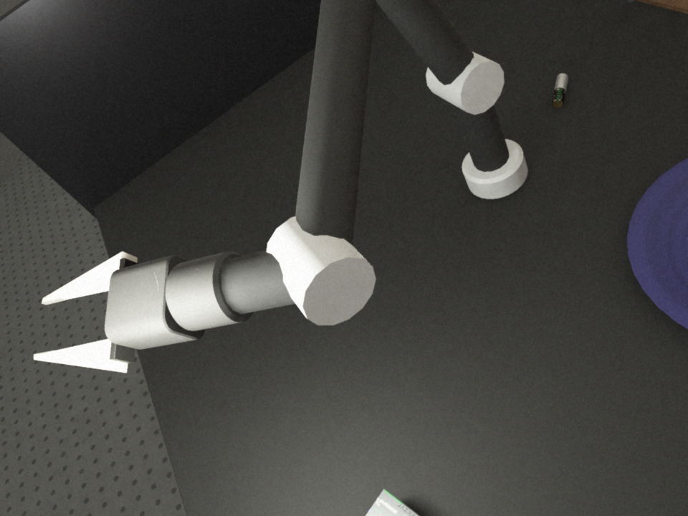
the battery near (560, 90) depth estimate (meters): 0.784
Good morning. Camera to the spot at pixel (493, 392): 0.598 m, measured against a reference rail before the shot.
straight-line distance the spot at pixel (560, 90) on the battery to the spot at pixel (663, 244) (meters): 0.271
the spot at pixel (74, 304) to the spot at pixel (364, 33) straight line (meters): 2.315
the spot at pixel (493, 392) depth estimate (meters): 0.598
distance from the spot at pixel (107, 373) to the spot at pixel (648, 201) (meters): 1.953
